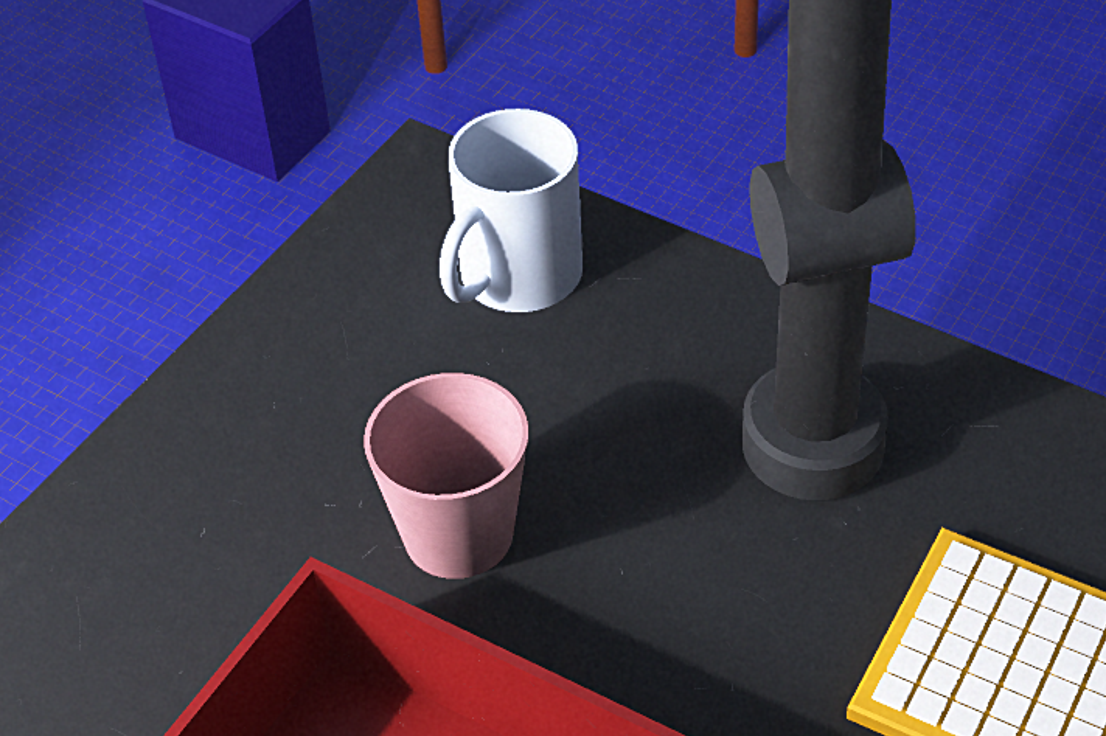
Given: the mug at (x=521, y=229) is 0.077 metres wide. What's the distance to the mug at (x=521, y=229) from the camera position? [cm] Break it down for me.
Physical span ≈ 7.7 cm (from the question)
Endpoints: (454, 210), (580, 210)
Span in the image = 580 - 454 = 126 px
Focal length ≈ 2010 px
Distance = focal length * physical span / span in the image = 2010 * 7.7 / 126 = 122.8 cm
